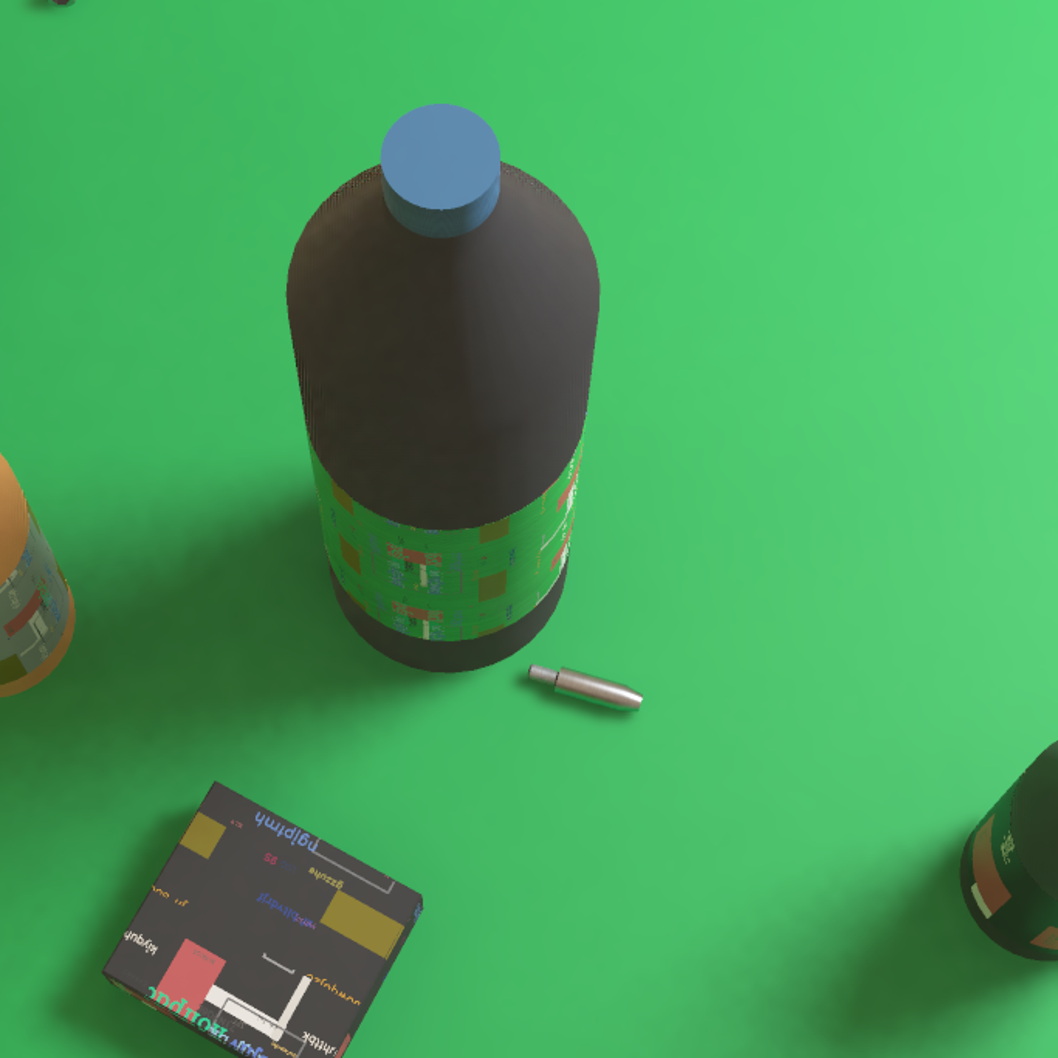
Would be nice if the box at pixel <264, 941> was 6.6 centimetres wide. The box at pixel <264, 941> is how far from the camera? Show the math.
Real span ≈ 8.3 cm
Edge pixels: (157, 877), (372, 1000)
Span in pixels = √((372 - 157)² + (1000 - 877)²) = 248 px
Focal length ≈ 2380 px
Depth = focal length · real span / span in pixels = 2380 · 8.3 / 248 = 79.7 cm
